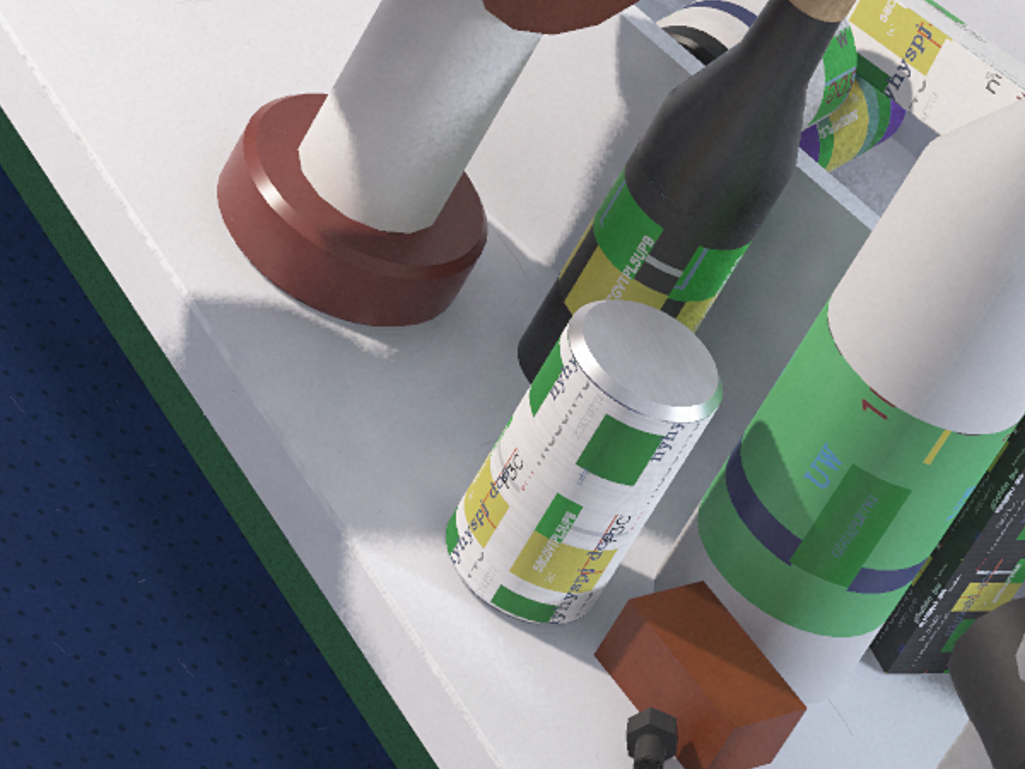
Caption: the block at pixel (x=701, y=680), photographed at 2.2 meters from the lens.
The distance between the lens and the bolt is 2.18 meters.
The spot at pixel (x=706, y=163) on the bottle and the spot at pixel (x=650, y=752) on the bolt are 0.23 meters apart.
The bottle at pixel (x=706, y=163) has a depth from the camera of 2.27 meters.
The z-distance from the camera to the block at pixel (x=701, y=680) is 2.2 meters.
